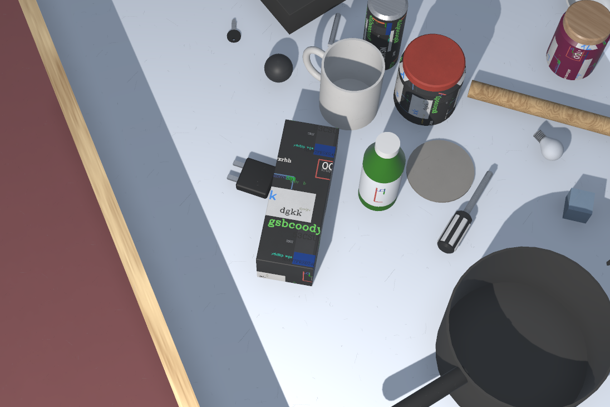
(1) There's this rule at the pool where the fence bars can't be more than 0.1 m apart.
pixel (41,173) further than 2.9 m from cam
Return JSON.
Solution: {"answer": false}
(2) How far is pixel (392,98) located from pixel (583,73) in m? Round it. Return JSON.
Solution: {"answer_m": 0.3}
